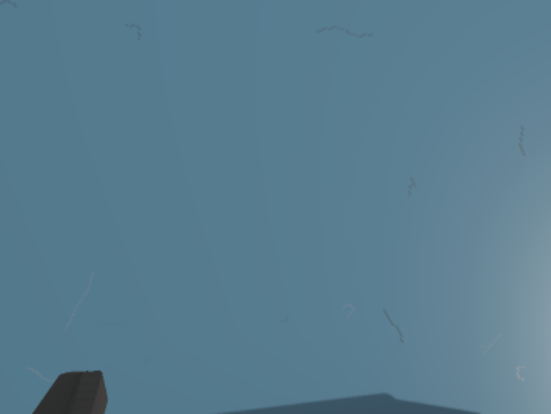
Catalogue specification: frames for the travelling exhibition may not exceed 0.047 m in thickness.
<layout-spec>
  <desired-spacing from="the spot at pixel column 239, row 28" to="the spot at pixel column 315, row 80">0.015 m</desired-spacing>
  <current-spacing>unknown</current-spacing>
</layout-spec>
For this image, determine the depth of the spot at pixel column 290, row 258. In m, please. 0.202
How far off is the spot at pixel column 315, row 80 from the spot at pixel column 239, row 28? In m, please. 0.019
